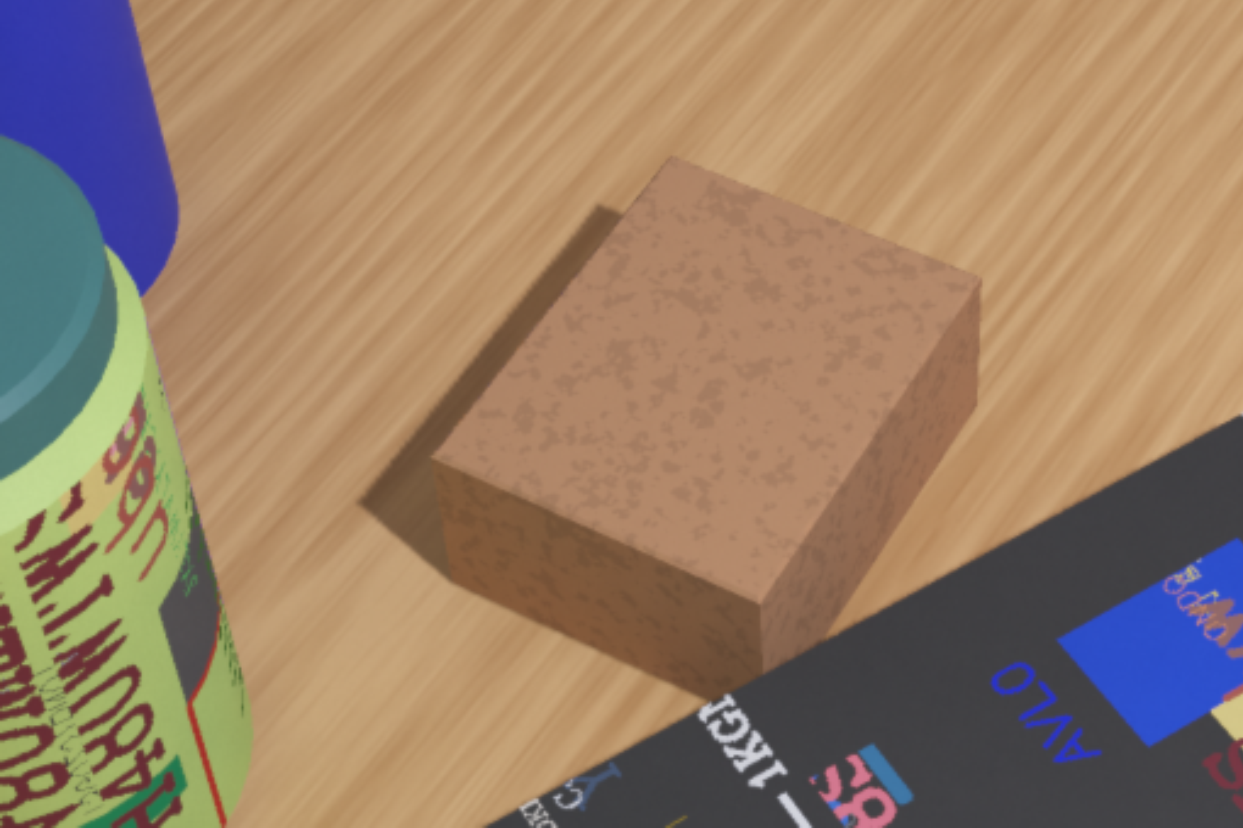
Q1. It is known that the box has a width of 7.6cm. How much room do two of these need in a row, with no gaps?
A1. 15.2cm

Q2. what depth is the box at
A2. about 55cm

